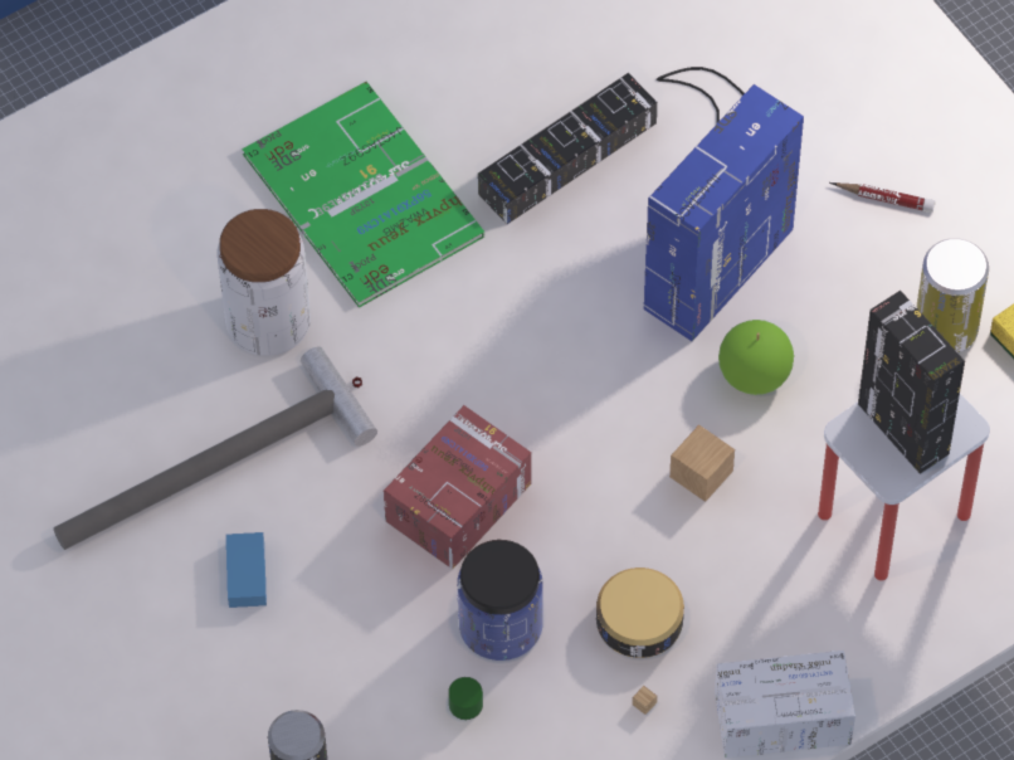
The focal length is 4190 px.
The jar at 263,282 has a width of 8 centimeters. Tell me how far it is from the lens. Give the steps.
True size = 8.0 cm (from the question)
Endpoints: (222, 287), (305, 276)
Size in pixels = √((305 − 222)² + (287 − 276)²) = 84 px
Distance from the camera = focal length × true size ÷ size in pixels = 4190 × 8.0 ÷ 84 = 399.0 cm
